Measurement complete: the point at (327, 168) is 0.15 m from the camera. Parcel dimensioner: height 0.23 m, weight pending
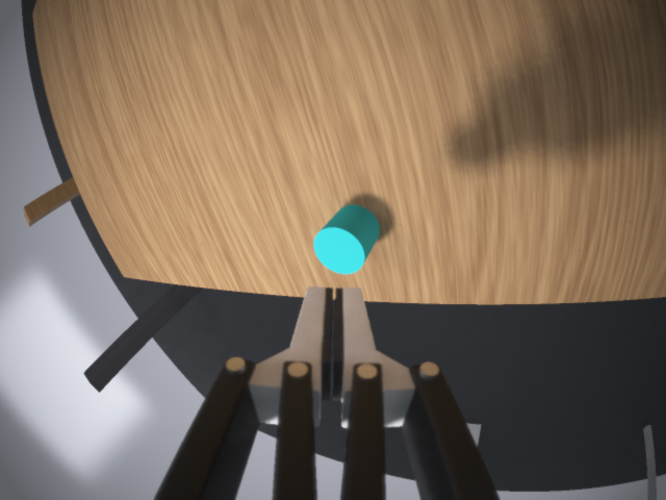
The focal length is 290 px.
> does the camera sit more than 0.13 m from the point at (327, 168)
yes
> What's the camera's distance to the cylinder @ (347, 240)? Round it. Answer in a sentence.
The camera sees the cylinder @ (347, 240) at a depth of 0.14 m.
